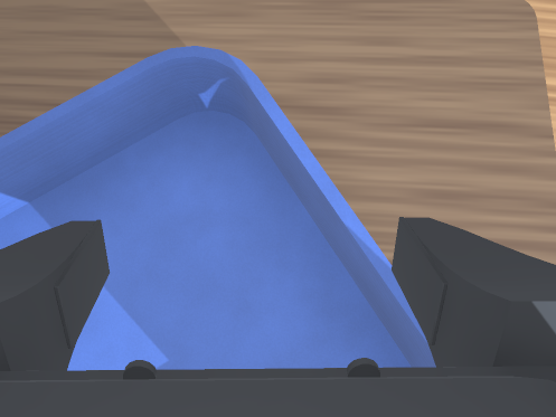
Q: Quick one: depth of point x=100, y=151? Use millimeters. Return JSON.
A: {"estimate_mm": 208}
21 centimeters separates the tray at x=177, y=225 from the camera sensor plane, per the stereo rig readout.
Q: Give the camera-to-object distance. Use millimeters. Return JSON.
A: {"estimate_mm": 210}
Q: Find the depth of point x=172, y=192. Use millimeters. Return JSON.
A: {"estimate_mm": 215}
